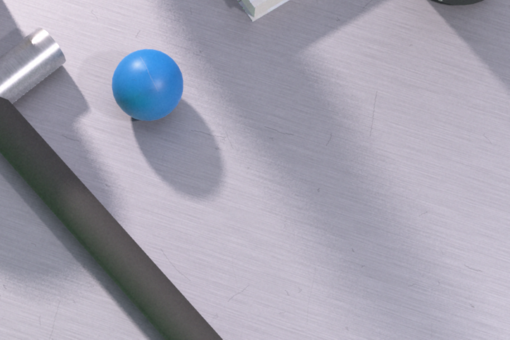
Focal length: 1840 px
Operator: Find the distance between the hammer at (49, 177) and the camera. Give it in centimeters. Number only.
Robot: 107.4
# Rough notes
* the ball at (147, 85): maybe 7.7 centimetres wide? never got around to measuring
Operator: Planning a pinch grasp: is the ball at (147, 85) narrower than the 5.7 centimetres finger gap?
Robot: Yes.
